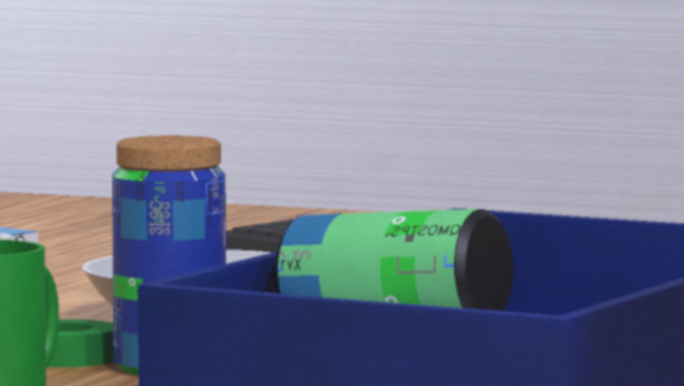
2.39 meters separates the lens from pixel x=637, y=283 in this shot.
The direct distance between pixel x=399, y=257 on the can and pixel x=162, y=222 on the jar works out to 0.16 meters.
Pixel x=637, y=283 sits 2.39 meters from the camera.
